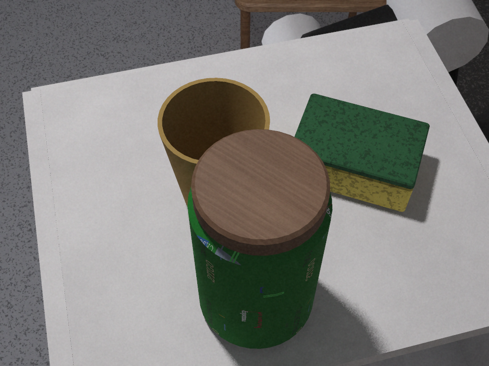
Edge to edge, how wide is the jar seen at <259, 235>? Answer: about 73 mm
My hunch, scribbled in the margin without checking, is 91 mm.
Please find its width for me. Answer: about 73 mm
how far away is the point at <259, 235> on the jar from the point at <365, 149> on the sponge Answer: about 184 mm
